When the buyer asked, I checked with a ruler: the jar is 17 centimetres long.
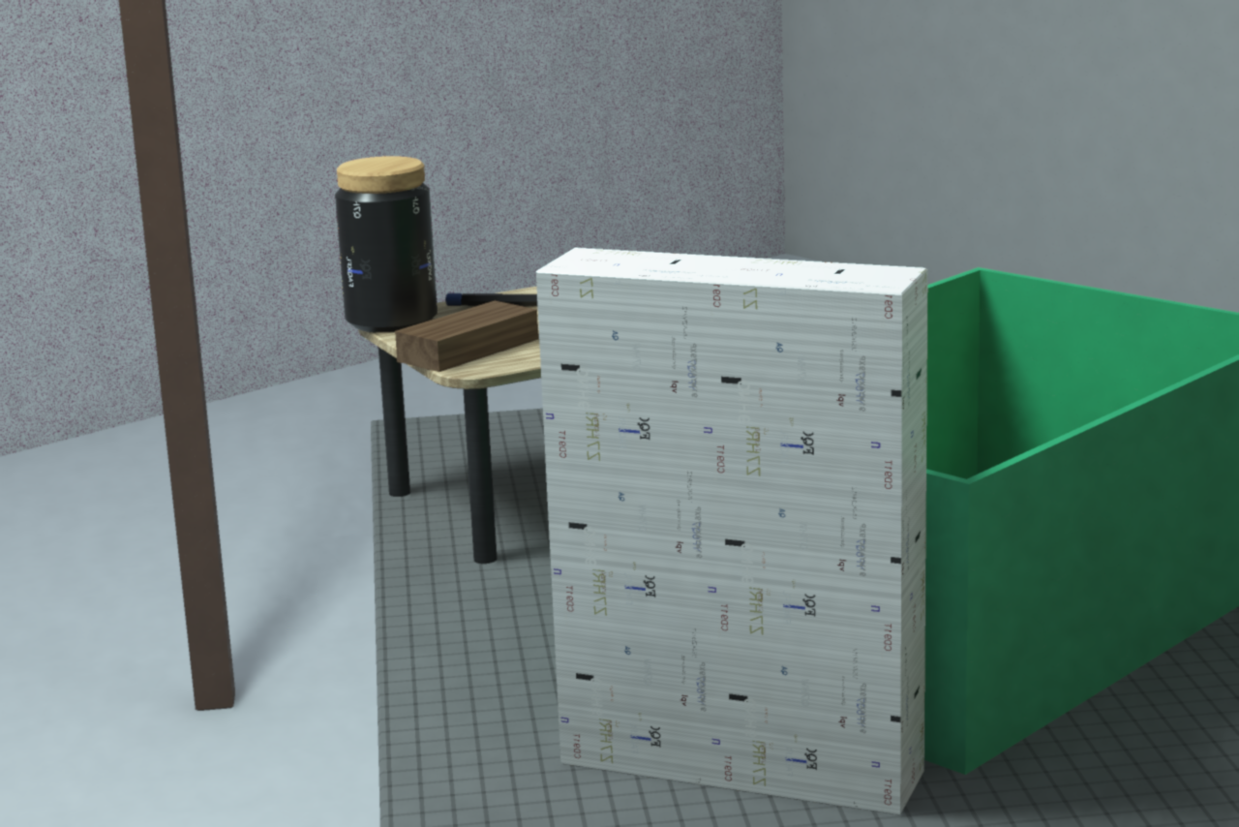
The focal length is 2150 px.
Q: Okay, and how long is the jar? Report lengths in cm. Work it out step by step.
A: Actual size = 17.0 cm (given)
Answer: 17.0 cm
